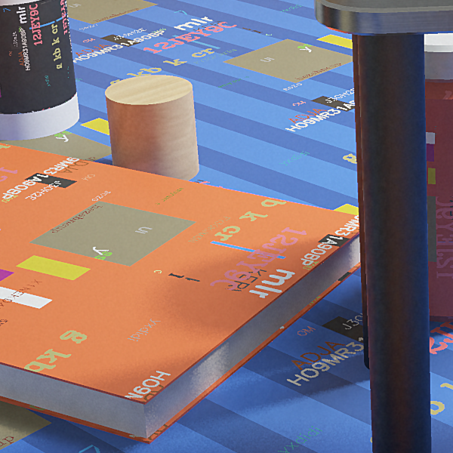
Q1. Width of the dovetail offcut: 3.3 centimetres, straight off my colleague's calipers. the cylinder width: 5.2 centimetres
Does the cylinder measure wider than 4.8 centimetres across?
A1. yes

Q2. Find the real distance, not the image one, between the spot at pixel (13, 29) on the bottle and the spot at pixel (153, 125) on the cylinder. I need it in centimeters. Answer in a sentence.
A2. It comes to 13.7 centimetres.

